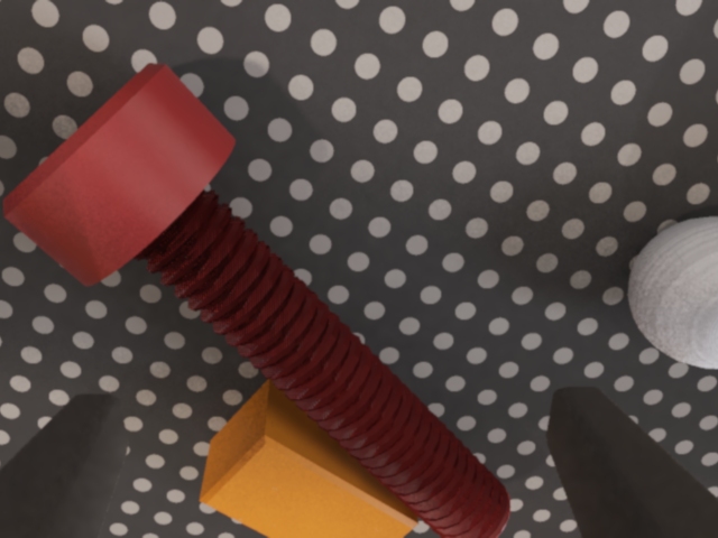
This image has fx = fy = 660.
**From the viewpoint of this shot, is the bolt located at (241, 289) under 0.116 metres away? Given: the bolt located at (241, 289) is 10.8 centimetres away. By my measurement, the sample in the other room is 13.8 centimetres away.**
yes

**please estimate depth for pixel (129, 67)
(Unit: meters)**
0.113

